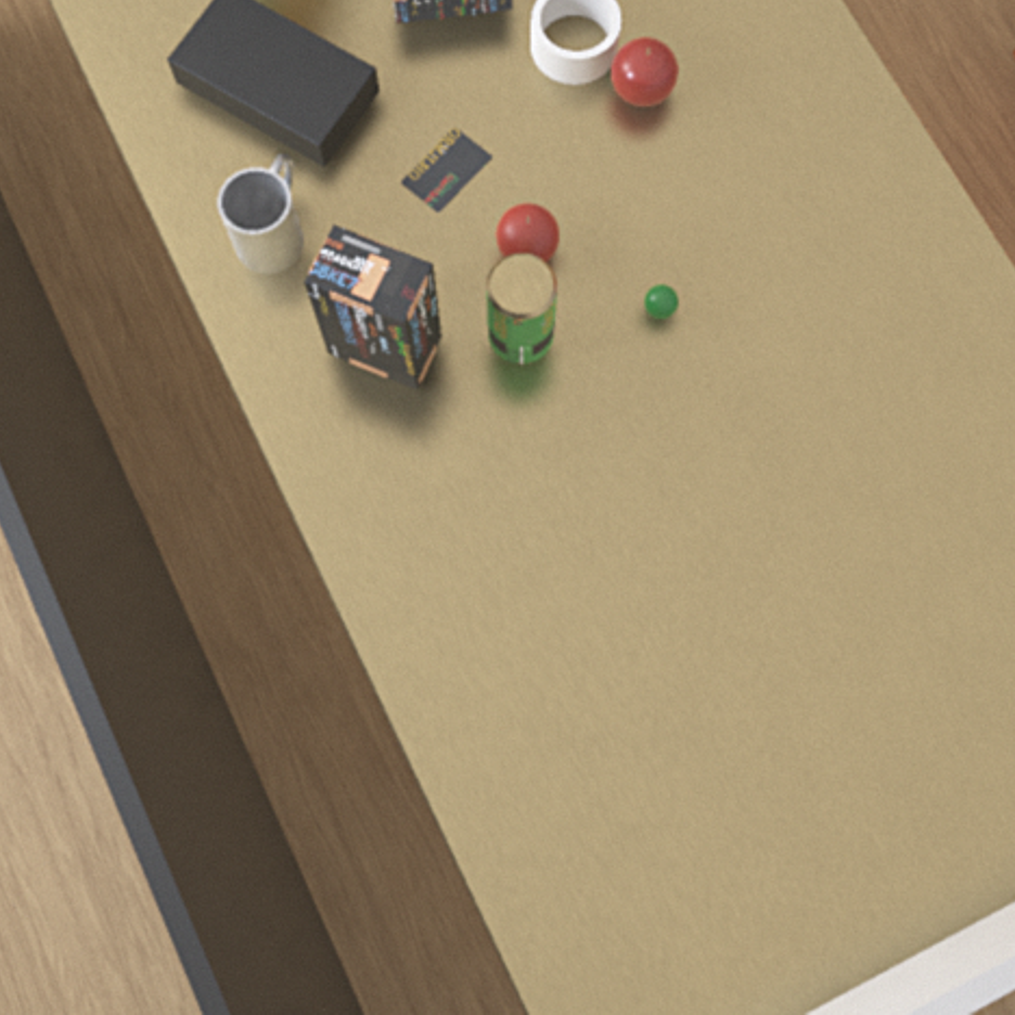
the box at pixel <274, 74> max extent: 0.2 metres
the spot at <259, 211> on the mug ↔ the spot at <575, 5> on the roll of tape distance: 0.4 metres
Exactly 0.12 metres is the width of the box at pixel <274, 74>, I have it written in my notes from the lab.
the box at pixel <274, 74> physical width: 0.12 metres
